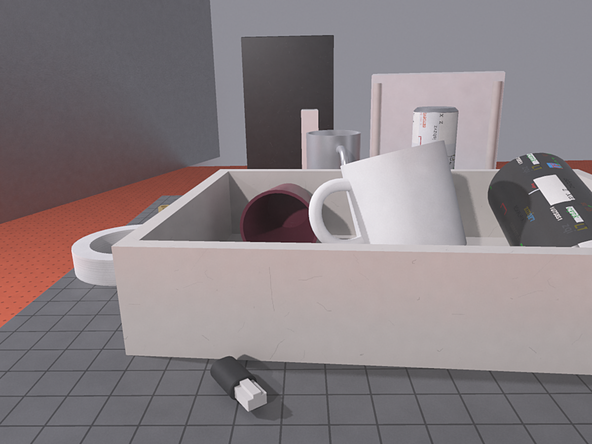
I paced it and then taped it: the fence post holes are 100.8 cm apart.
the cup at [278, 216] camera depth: 51.6 cm.
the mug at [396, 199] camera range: 34.7 cm.
